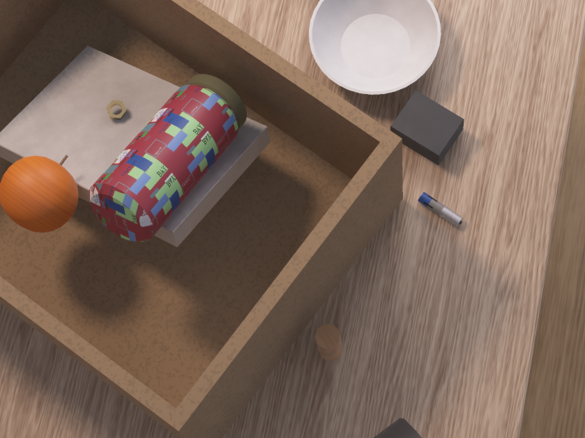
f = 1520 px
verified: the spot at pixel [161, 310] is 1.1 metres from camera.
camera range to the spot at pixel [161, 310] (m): 1.1
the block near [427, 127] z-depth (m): 1.1
